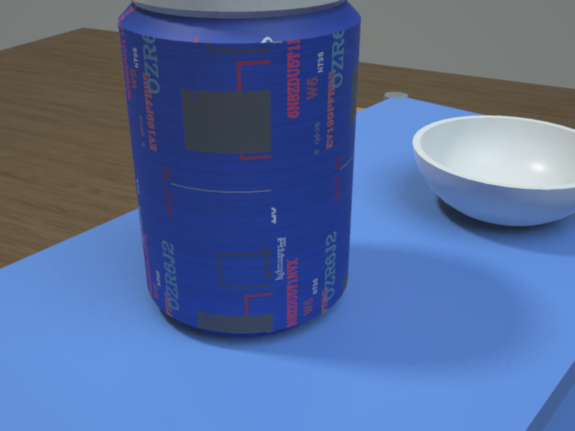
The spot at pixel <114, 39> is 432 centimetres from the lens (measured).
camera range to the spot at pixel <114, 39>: 432 centimetres.
